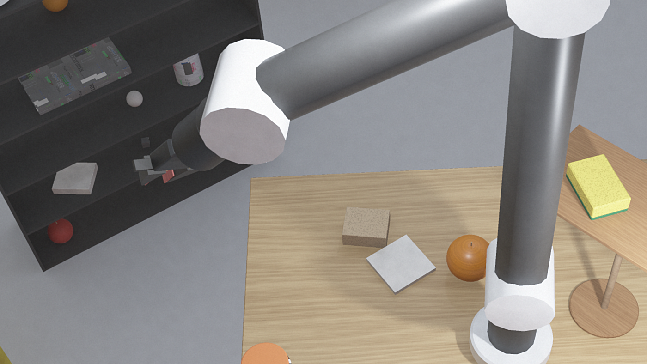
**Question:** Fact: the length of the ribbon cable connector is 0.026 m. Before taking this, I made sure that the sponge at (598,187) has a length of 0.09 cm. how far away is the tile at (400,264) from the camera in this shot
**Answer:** 1.7 m

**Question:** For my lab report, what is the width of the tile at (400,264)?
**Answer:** 0.09 m

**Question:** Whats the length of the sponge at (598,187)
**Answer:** I think there's been a mix-up: it looks like 0.09 m, not 0.09 cm.

